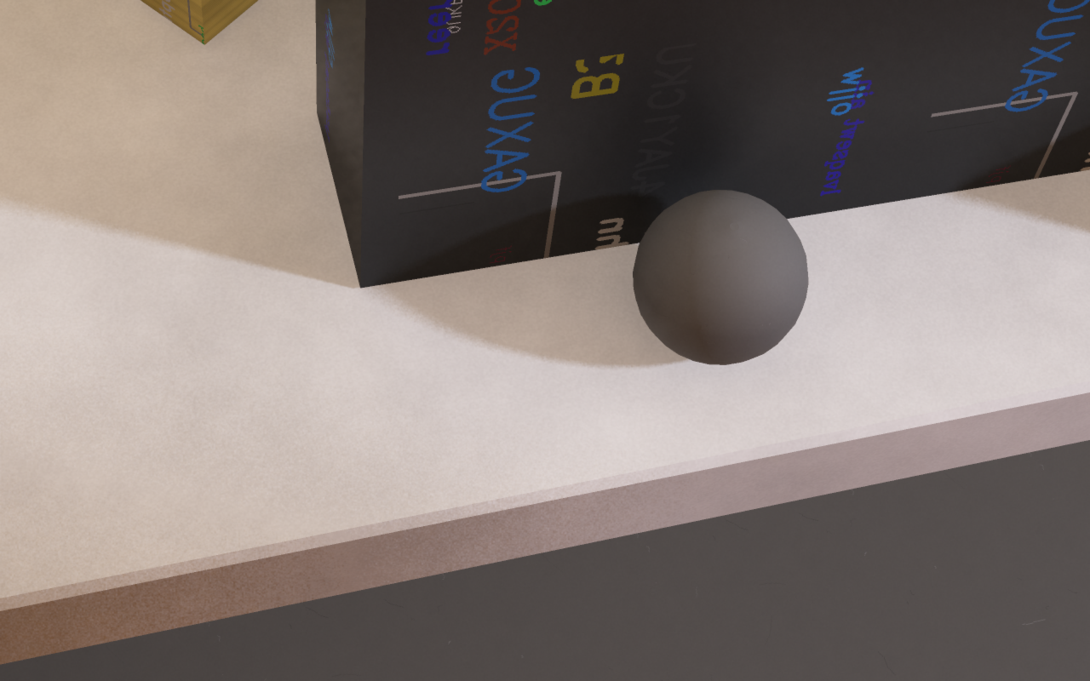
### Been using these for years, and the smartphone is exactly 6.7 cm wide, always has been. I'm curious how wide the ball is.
3.9 cm, roughly.

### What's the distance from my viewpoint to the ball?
Somewhere near 45.9 cm.

